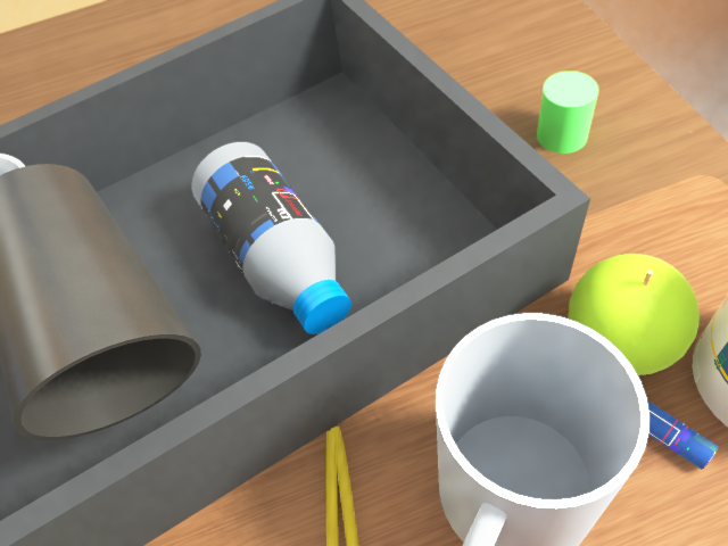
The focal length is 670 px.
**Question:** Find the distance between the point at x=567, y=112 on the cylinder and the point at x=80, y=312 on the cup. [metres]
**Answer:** Approx. 0.315 meters

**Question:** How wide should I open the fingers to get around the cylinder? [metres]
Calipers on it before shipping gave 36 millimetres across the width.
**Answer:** 0.036 meters

